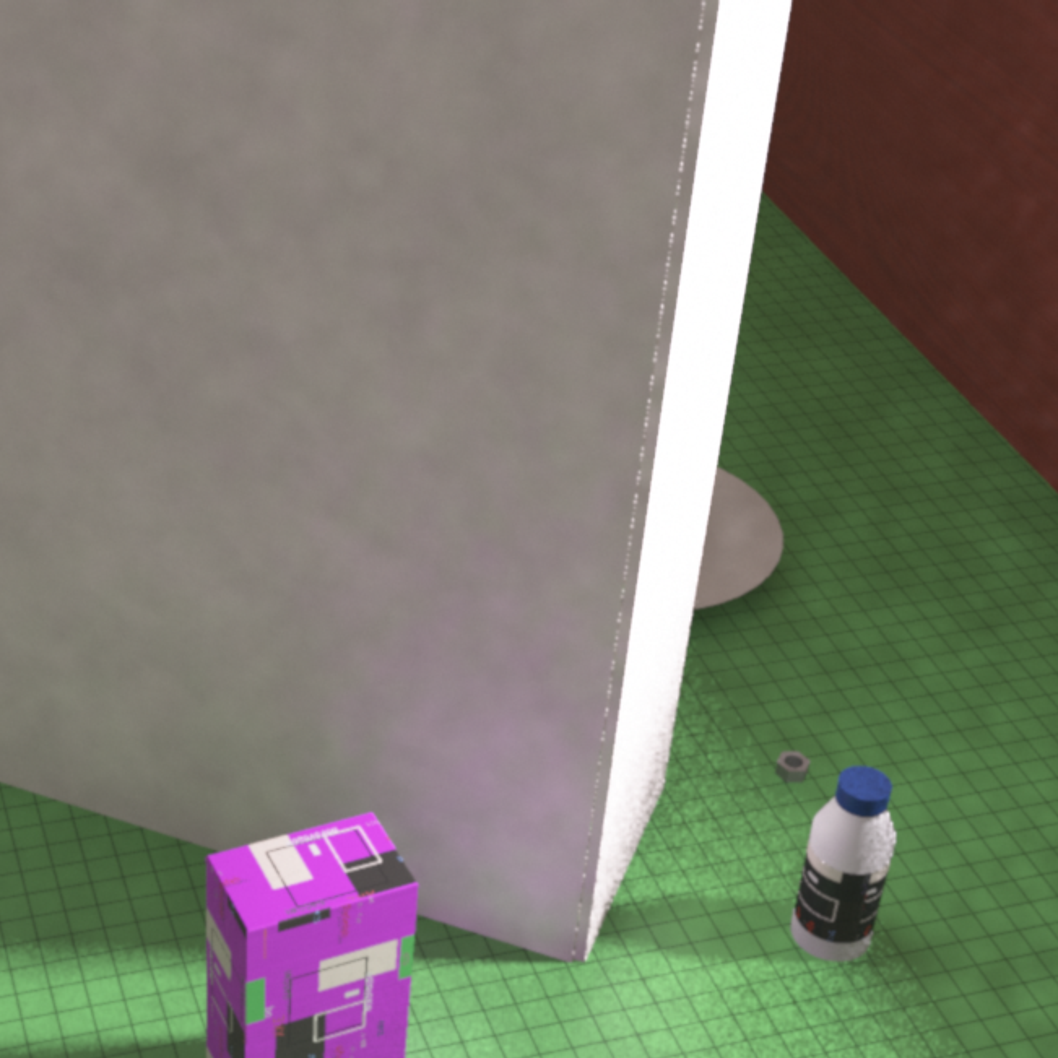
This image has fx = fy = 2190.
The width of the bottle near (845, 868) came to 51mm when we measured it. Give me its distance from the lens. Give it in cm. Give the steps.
Actual size ~ 5.1 cm (given)
Edge pixels: (807, 853), (885, 873)
Size in the image = sqrt((885 - 807)**2 + (873 - 853)**2) = 81 px
Distance from the camera = focal length * actual size / size in the image = 2190 * 5.1 / 81 = 137.9 cm
